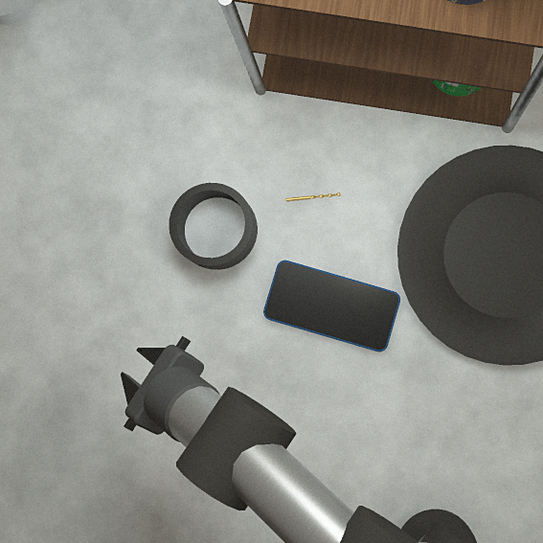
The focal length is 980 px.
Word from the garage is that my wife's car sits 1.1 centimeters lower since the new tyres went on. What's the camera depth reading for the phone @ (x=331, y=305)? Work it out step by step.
True span ≈ 14.6 cm
Endpoints: (270, 287), (393, 323)
Span in the image = √((393 − 270)² + (323 − 287)²) = 128 px
Distance from the camera = focal length × true span ÷ span in the image = 980 × 14.6 ÷ 128 = 111.8 cm
